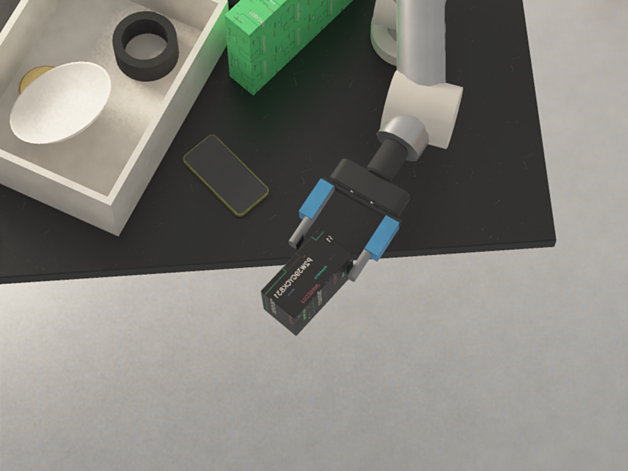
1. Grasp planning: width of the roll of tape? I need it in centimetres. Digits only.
10
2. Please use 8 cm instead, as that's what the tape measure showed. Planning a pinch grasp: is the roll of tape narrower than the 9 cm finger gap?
Yes
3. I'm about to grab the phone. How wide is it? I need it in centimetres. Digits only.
5
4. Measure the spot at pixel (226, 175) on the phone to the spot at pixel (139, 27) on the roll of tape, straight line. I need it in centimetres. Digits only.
23
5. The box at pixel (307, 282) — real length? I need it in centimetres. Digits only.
11
